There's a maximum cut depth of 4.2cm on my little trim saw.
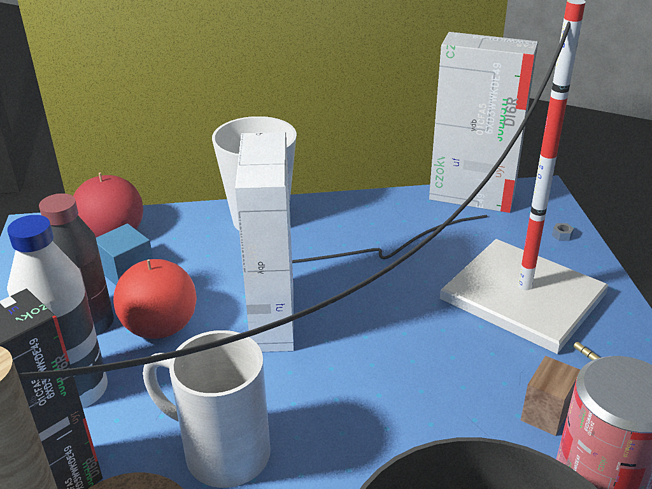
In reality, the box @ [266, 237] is 4.1cm wide.
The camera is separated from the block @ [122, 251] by 75.7cm.
